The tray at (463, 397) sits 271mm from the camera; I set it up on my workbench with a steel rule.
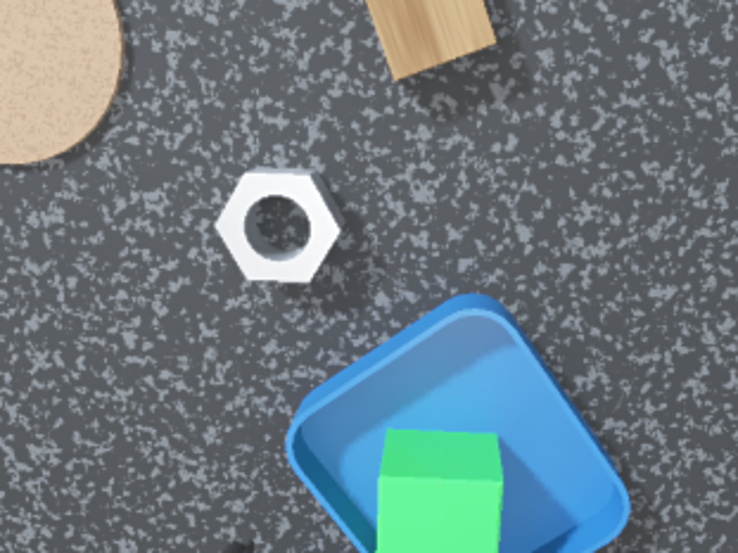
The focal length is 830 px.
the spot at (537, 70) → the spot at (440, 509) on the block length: 133mm.
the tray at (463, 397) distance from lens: 271mm.
